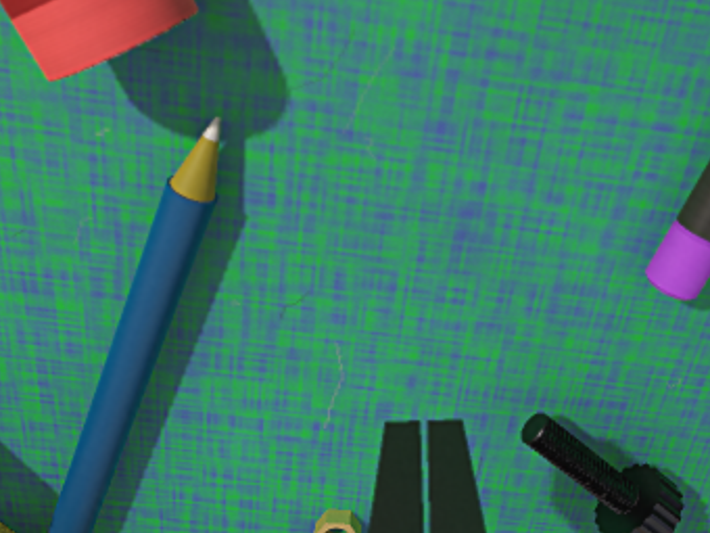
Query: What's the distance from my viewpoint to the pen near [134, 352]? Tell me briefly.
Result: Estimated at 0.169 m.
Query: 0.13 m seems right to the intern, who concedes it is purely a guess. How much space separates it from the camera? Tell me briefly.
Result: Somewhere near 0.169 m.
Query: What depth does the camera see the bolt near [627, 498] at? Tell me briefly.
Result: 0.174 m.
